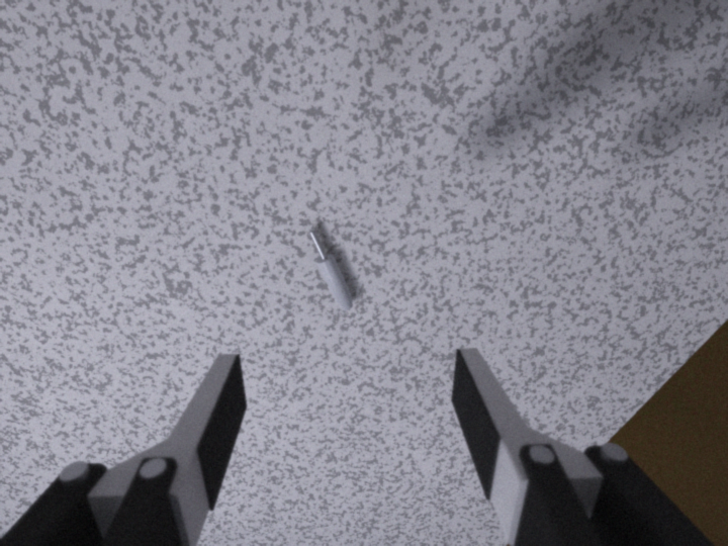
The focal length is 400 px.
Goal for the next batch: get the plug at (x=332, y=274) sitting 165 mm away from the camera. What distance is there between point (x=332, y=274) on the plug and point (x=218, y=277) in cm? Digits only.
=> 6.7
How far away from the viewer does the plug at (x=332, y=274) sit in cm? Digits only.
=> 22.5
